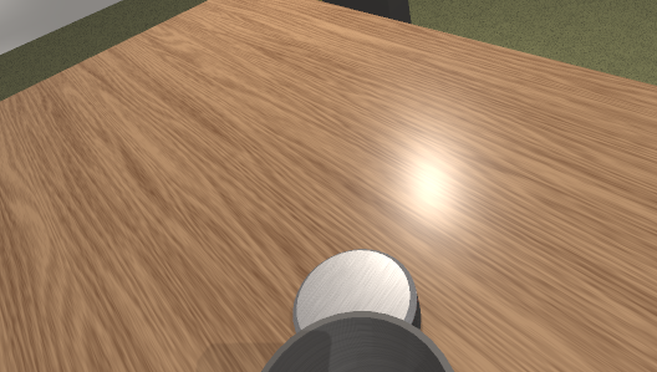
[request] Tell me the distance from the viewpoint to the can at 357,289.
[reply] 273 mm
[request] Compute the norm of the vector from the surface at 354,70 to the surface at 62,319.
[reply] 416 mm
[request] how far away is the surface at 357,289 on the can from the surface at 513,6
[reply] 2318 mm
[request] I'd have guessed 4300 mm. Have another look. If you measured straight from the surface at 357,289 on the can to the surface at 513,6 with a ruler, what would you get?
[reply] 2318 mm
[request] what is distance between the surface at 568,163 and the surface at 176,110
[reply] 499 mm
